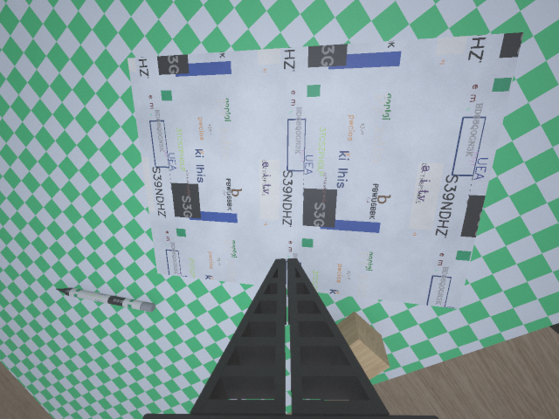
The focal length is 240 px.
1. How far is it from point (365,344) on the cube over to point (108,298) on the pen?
28 centimeters
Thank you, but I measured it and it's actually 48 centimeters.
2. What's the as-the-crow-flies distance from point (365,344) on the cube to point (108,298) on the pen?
48 centimeters
